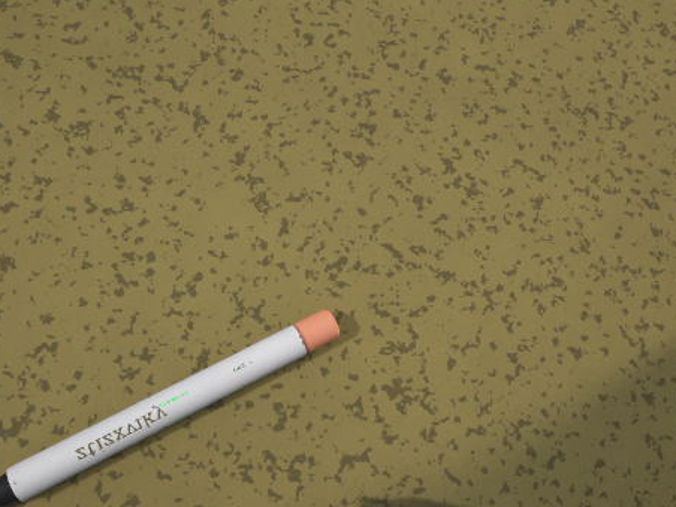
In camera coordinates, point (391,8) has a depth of 20.4cm.
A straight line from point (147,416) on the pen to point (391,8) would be 13.8cm long.
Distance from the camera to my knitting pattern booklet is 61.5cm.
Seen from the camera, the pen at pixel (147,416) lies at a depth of 14.7cm.
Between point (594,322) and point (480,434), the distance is 4.5cm.
